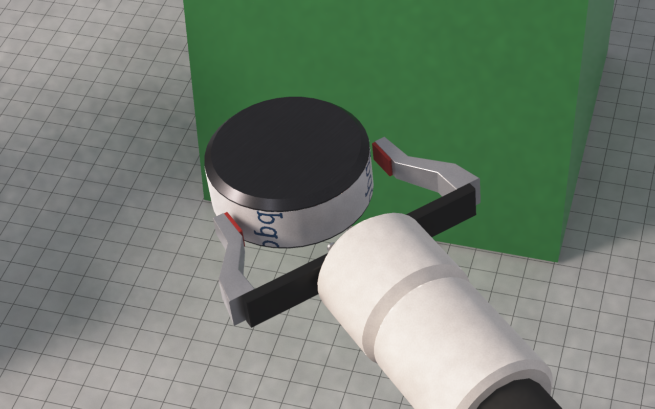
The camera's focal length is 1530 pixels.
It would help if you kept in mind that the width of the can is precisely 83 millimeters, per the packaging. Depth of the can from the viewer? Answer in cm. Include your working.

Actual size = 8.3 cm, as given
Edge pixels: (207, 180), (371, 164)
Apparent size = sqrt((371 - 207)^2 + (180 - 164)^2) = 165 px
Depth = focal length * actual size / apparent size = 1530 * 8.3 / 165 = 77.0 cm
